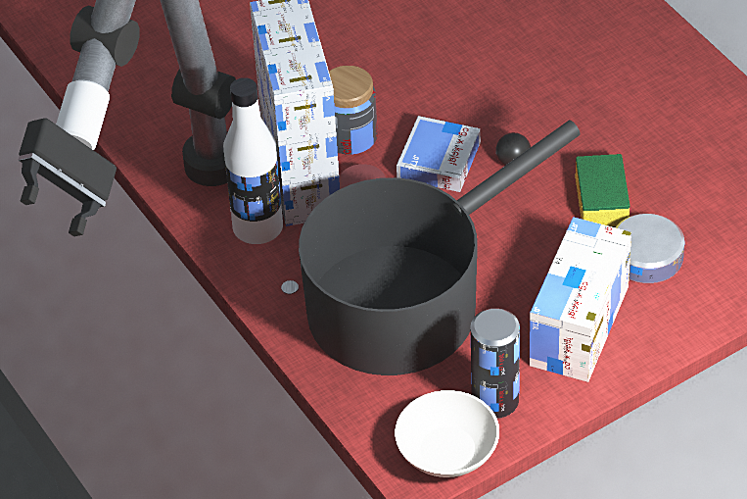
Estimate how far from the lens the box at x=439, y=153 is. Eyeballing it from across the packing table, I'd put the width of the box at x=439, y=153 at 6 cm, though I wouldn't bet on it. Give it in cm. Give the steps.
Real size: about 8.4 cm
Opposite edges: (405, 145), (472, 161)
Apparent size = sqrt((472 - 405)^2 + (161 - 145)^2) = 69 px
Focal length: about 2510 px
Distance = focal length * real size / apparent size = 2510 * 8.4 / 69 = 305.6 cm
